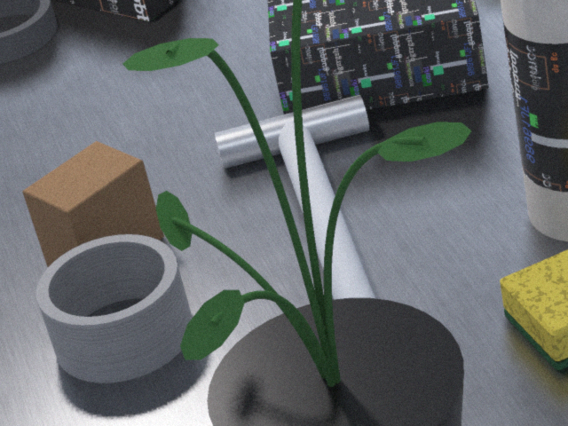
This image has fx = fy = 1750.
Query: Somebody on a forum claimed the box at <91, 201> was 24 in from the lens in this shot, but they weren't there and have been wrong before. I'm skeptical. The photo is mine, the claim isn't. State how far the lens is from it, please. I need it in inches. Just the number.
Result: 45.6
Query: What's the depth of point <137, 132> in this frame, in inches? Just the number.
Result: 52.7
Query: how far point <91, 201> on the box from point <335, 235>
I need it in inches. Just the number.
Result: 6.5
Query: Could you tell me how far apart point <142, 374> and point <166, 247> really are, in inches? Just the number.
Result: 3.3
